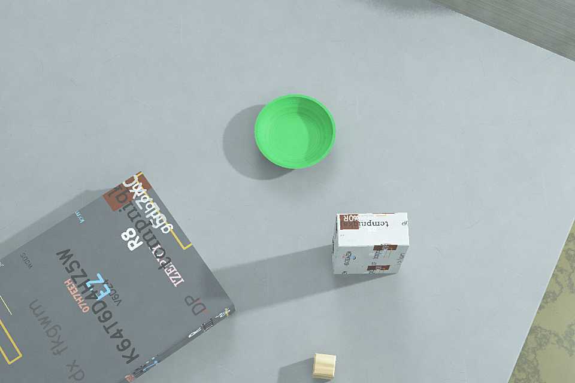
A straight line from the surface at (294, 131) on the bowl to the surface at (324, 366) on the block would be 25.5 centimetres long.
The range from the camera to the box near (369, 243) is 88.7 centimetres.
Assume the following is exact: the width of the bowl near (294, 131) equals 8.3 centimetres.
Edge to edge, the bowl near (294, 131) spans 8.3 centimetres.
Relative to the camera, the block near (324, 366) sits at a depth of 90.1 centimetres.
